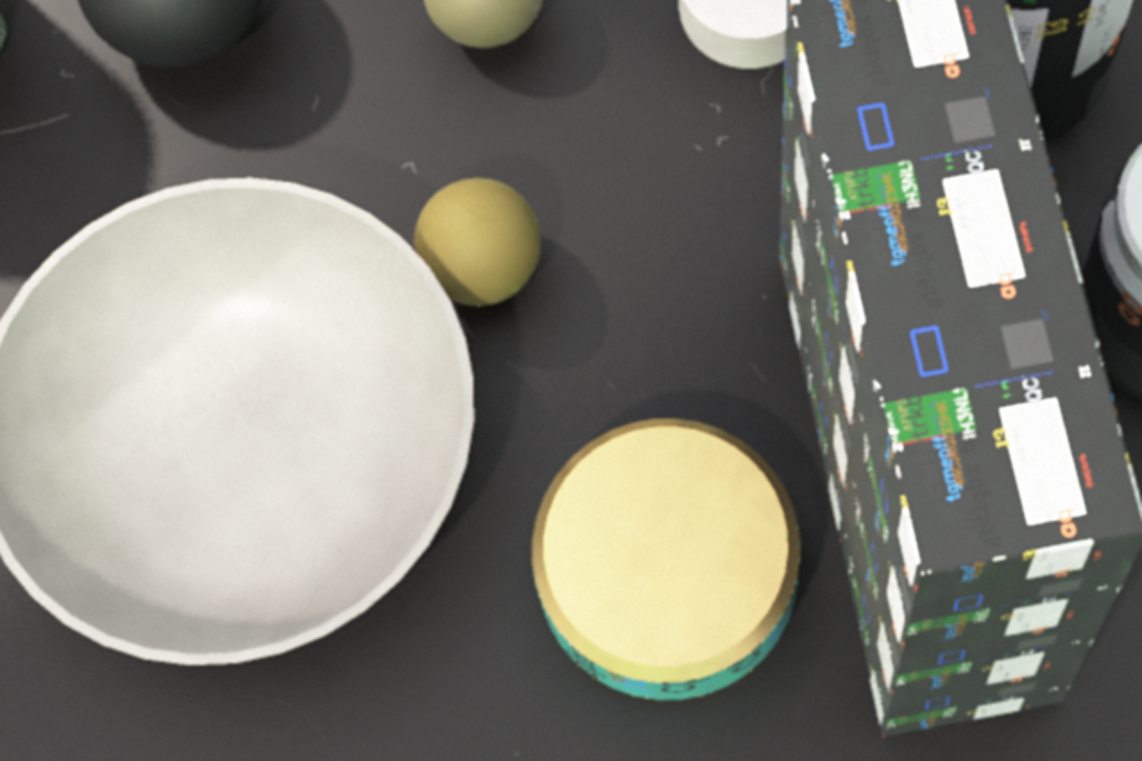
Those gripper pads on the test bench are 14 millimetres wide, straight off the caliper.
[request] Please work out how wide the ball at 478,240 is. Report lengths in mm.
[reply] 39 millimetres.
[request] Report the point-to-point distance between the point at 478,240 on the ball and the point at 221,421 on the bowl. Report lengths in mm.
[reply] 108 millimetres.
